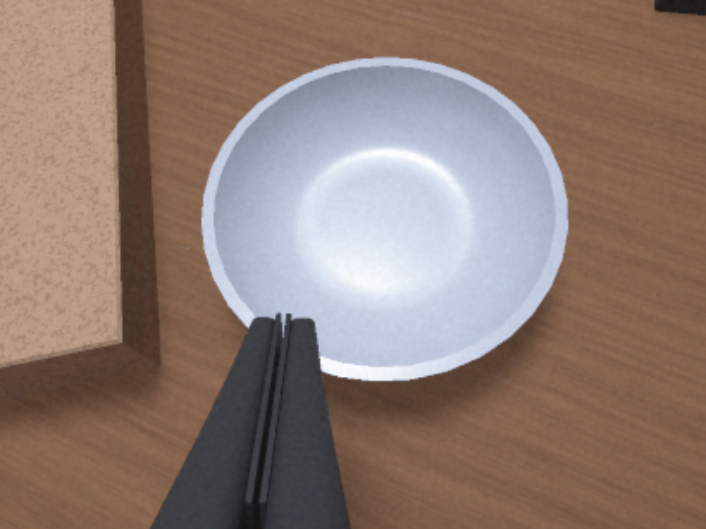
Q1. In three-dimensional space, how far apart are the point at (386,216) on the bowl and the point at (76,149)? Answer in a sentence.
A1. In the real scene, the point at (386,216) on the bowl and the point at (76,149) are separated by 84 mm, point to point.

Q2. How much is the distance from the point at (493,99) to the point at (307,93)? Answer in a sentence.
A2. From the point at (493,99) to the point at (307,93) it is 51 mm.

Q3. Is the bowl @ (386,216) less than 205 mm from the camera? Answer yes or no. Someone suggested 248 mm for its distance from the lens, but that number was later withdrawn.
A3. Yes

